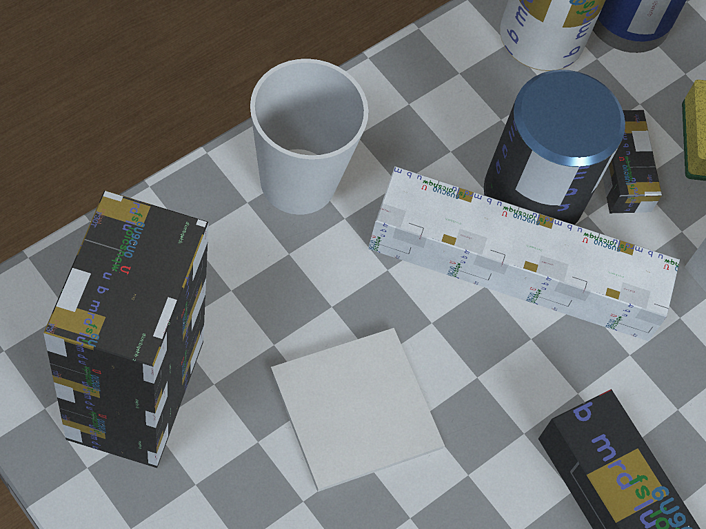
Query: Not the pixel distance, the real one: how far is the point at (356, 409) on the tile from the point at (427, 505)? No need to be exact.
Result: I get 0.08 meters.
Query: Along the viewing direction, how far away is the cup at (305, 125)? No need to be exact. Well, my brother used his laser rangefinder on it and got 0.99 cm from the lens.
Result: It looks closer to 0.99 meters, so I'd double-check that 0.99 cm.
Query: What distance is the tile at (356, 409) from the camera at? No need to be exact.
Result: About 0.93 meters from the camera.
